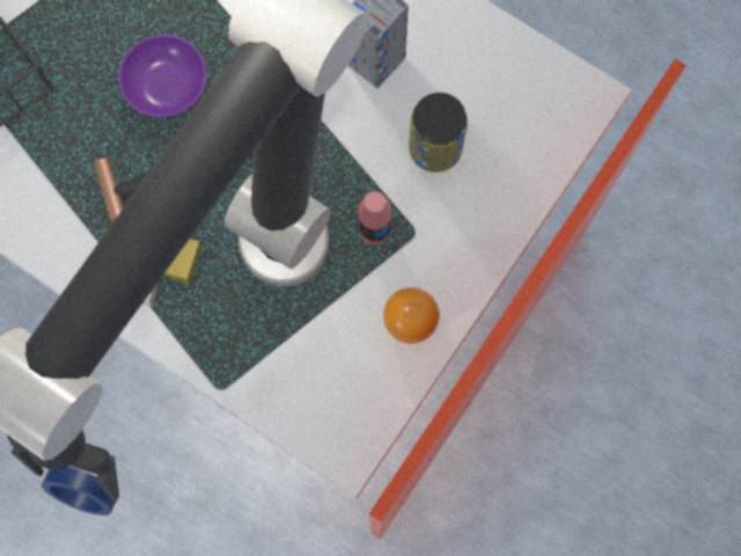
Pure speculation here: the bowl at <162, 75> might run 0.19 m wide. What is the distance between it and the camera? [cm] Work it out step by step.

True span ~ 13.2 cm
Edge pixels: (119, 75), (205, 75)
Apparent span = 205 - 119 = 86 px
Focal length ~ 1230 px
Depth = focal length * true span / apparent span = 1230 * 13.2 / 86 = 188.8 cm
